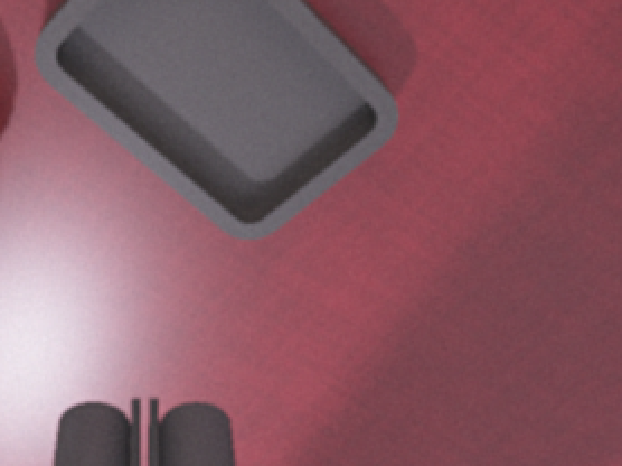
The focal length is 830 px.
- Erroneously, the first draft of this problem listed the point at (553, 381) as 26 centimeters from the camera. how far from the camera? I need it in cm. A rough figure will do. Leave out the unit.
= 36
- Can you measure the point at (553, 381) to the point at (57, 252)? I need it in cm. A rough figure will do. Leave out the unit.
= 21
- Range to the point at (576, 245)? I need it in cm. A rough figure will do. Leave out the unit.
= 33
